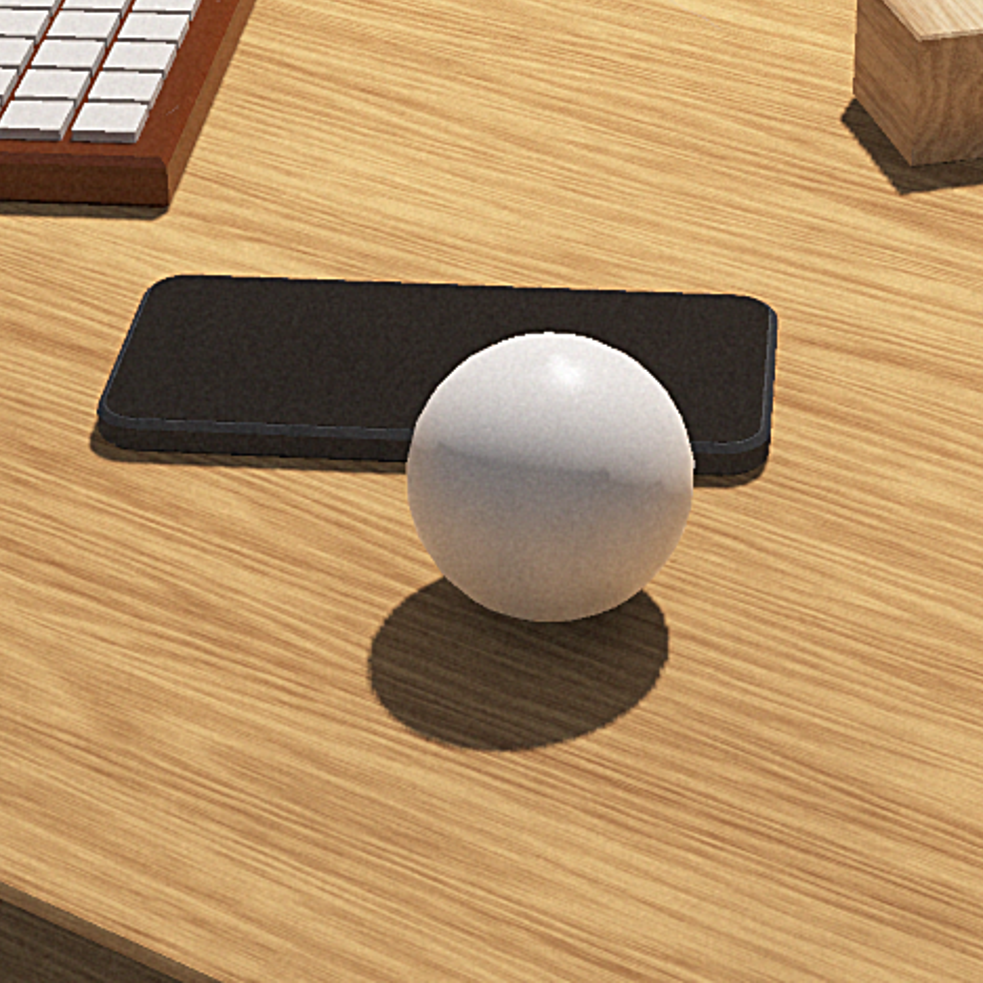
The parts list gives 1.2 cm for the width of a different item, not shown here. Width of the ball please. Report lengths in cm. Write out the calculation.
Distance from the camera ≈ 64.3 cm
Edges: (406, 477), (692, 477)
Apparent size = 692 − 406 = 286 px
Focal length ≈ 3320 px
True size = distance from the camera × apparent size / focal length = 64.3 × 286 / 3320 = 5.5 cm
